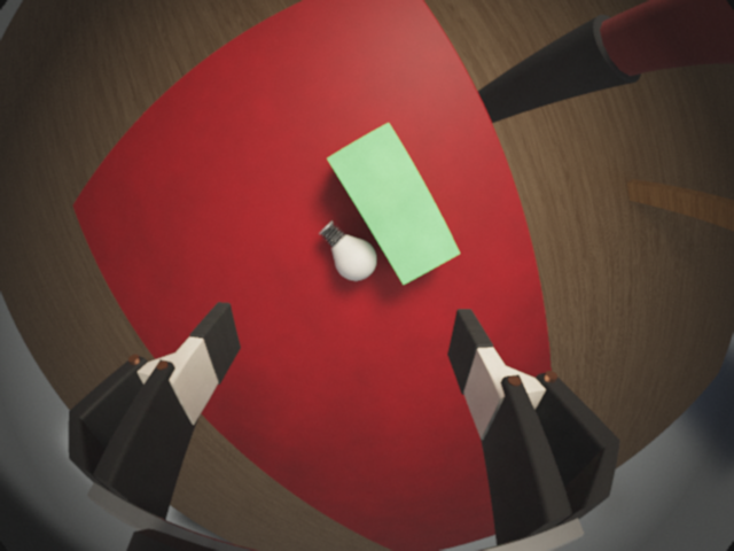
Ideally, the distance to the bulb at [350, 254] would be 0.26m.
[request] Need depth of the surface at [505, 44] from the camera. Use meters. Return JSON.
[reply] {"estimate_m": 0.815}
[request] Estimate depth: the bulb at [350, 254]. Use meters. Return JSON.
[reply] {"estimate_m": 0.226}
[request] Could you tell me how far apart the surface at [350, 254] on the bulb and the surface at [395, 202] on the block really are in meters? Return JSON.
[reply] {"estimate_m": 0.056}
